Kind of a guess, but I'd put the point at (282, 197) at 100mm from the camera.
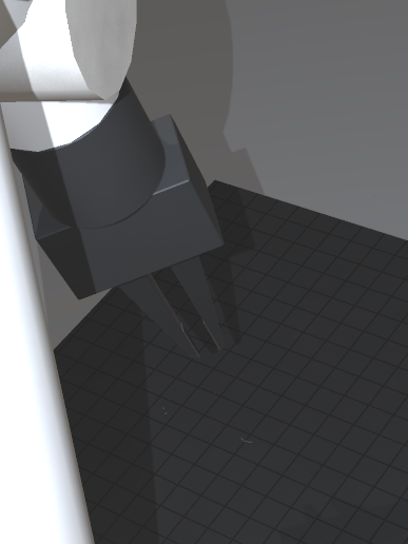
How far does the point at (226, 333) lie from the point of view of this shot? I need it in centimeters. 119.4 centimeters
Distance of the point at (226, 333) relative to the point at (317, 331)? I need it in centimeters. 7.2 centimeters
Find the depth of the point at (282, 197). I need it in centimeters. 234.6 centimeters
